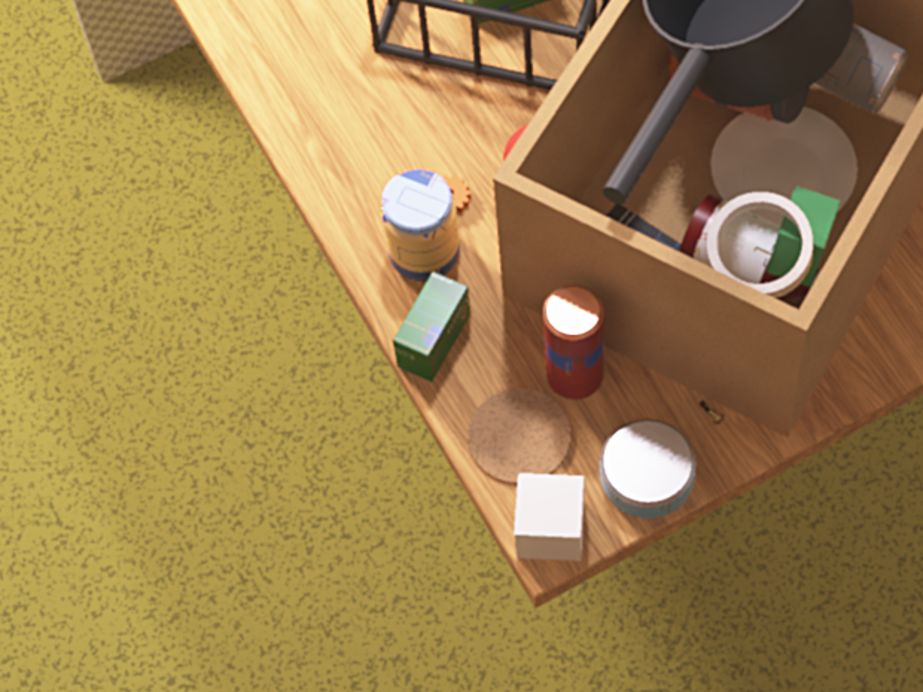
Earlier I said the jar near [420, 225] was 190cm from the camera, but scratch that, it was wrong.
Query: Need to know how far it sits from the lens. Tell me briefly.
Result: The jar near [420, 225] sits about 210cm away.
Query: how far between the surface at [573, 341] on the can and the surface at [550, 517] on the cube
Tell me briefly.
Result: Just about 15cm.
